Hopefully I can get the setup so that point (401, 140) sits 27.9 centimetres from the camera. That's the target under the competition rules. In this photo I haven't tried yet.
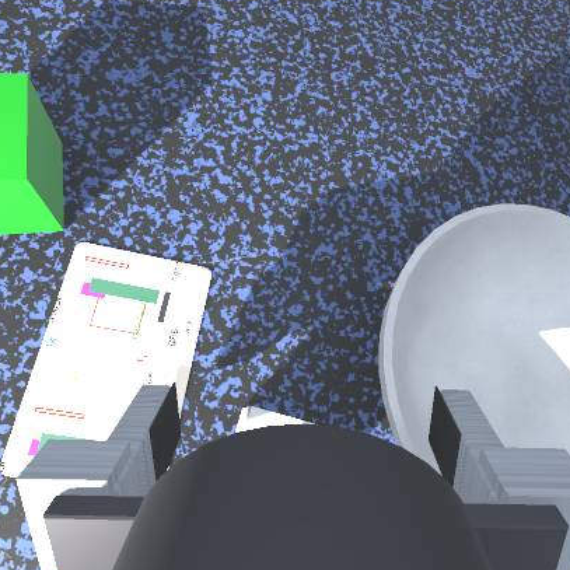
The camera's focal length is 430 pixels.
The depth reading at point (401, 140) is 22 centimetres.
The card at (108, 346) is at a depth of 16.4 centimetres.
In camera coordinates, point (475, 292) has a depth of 19.3 centimetres.
